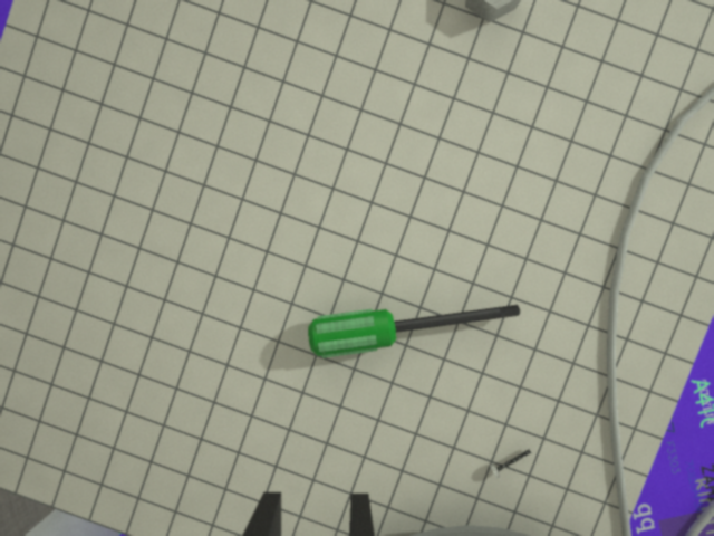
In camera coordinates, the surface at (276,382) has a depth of 23.9cm.
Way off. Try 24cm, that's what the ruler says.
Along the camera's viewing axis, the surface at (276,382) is 24cm out.
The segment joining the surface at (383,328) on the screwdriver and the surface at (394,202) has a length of 6.6cm.
